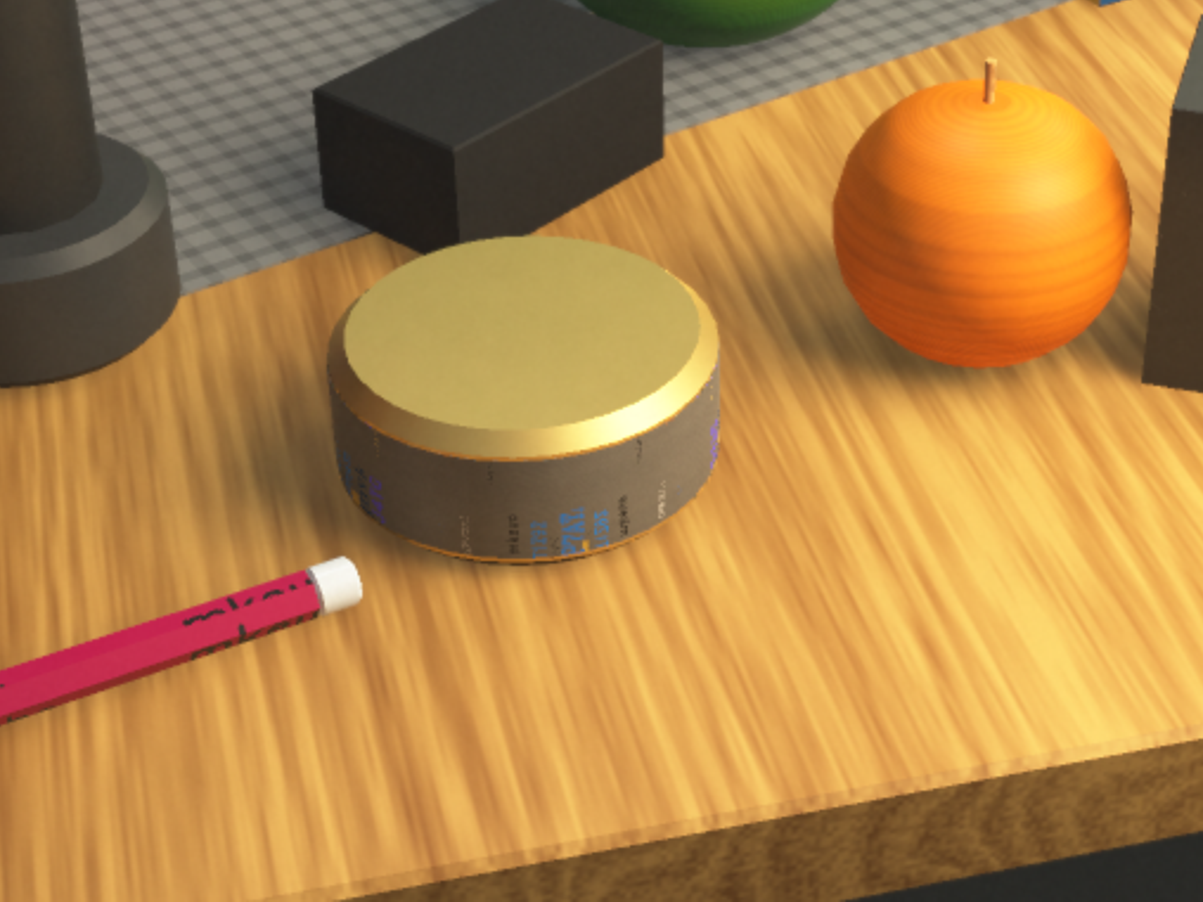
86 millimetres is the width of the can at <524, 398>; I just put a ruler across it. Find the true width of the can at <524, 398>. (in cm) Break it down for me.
True size ≈ 8.6 cm (given)
Answer: 8.6 cm
